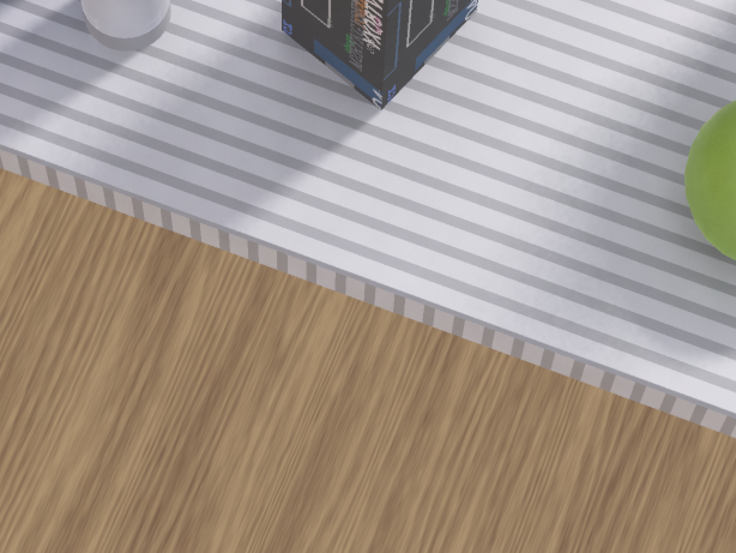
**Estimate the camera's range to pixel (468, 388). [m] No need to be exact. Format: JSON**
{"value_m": 2.1}

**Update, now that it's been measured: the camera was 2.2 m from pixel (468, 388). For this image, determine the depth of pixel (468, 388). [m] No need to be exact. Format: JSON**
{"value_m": 2.2}

